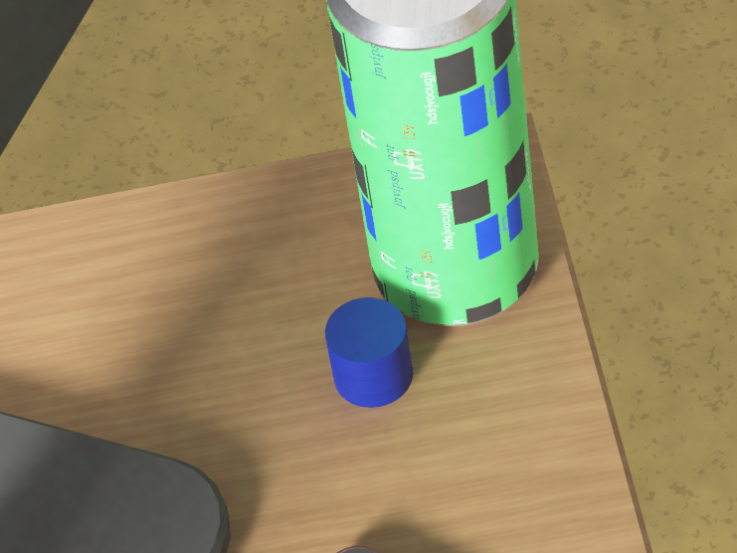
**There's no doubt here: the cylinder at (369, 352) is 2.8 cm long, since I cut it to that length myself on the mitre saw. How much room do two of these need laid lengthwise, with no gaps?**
That comes to 5.6 cm.

